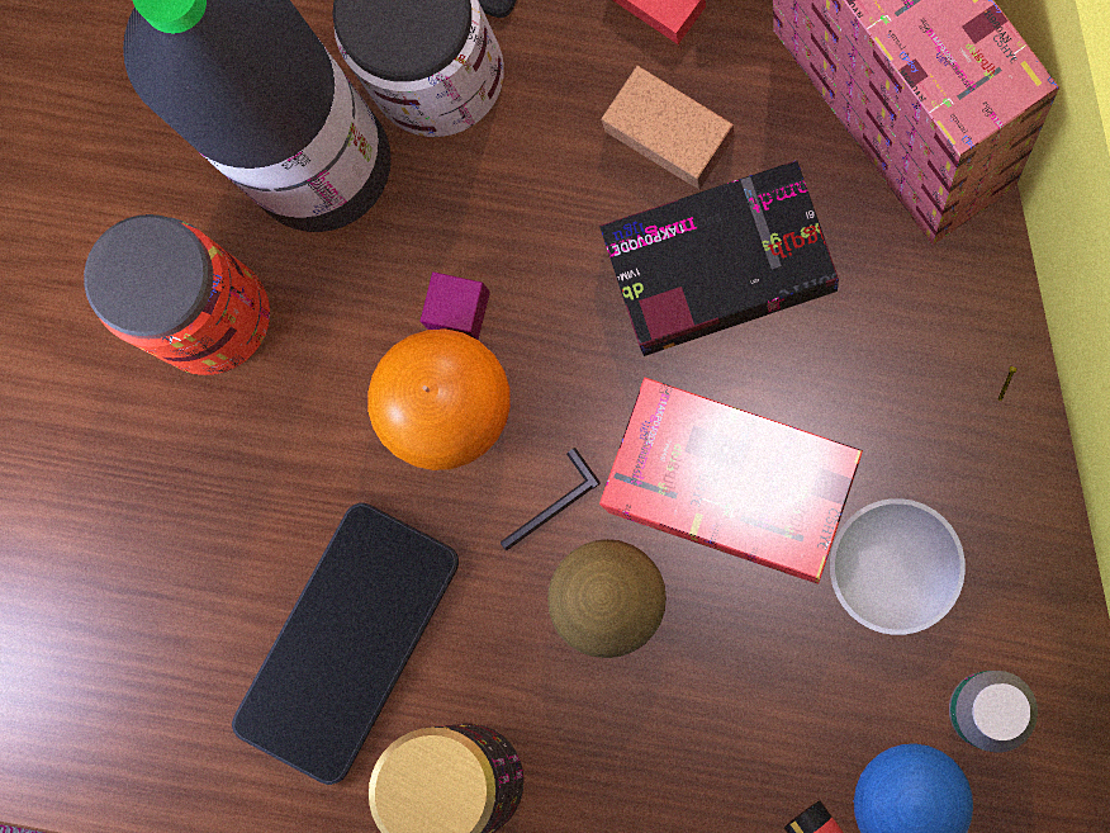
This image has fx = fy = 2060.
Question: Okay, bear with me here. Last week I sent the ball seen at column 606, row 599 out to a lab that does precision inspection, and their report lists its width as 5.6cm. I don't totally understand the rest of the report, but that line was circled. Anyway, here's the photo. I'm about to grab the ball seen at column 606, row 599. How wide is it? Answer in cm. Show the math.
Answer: Physical size = 5.6 cm (given)
No estimate is needed, so the answer is 5.6 cm.
